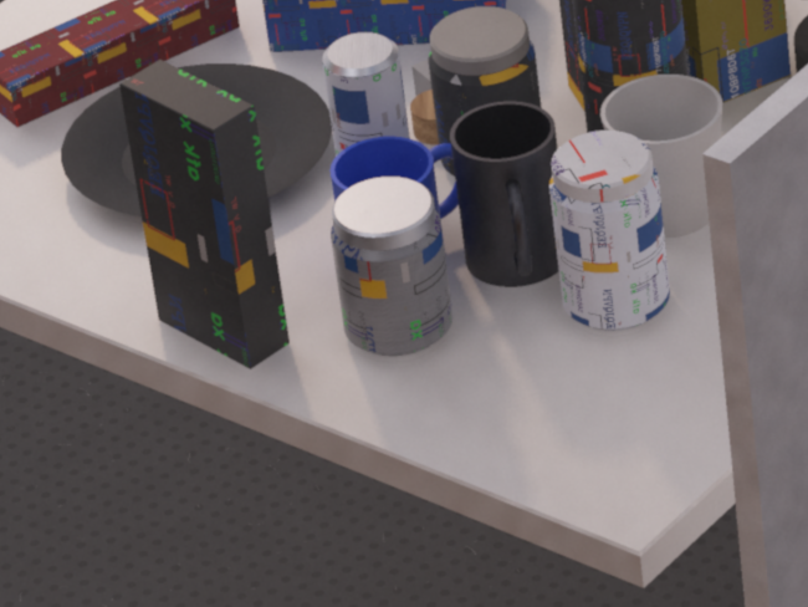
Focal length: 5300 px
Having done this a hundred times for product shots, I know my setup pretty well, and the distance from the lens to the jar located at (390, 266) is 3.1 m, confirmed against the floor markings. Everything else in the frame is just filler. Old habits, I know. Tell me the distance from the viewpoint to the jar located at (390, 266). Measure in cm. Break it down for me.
Depth ≈ 310.0 cm (your figure)
So the depth is 310.0 cm.
